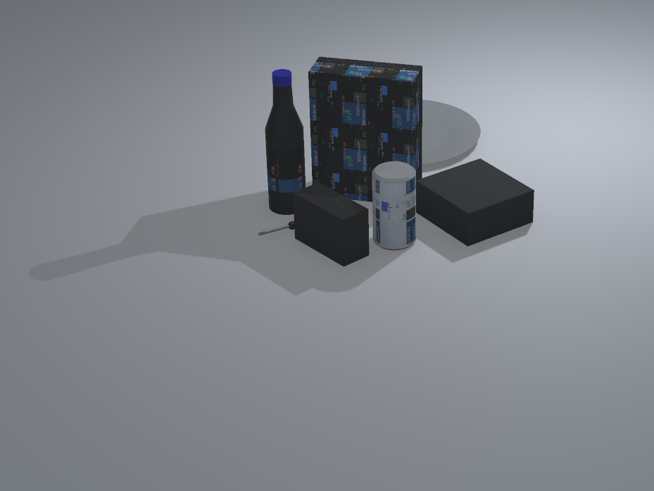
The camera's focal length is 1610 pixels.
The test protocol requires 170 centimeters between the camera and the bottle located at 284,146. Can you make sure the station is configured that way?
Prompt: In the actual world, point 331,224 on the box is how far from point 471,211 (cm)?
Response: 21 cm

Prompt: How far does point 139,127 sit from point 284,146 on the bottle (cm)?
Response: 44 cm

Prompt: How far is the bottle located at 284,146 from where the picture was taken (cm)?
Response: 249 cm

